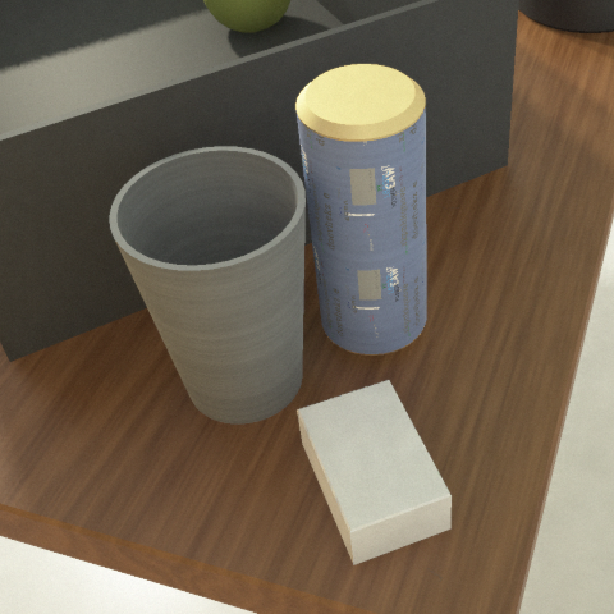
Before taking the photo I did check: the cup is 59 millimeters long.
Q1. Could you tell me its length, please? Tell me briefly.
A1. The span of the cup along its longest direction is 59 millimeters.

